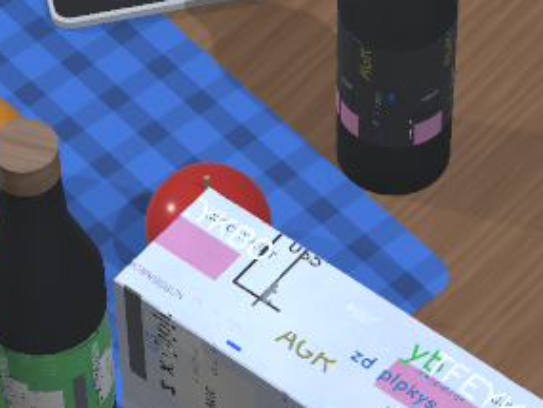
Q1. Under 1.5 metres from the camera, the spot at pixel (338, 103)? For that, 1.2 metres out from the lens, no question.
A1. Yep

